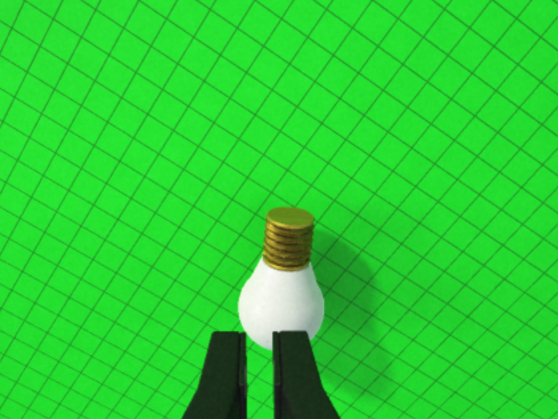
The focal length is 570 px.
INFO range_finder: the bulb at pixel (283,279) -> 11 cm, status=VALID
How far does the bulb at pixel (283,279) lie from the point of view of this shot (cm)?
11 cm
